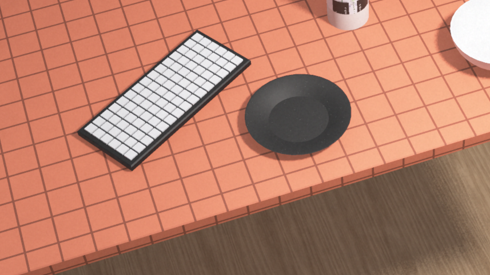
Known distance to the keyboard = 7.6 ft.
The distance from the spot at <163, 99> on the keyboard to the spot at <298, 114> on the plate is 0.9 ft.
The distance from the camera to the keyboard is 7.6 ft.
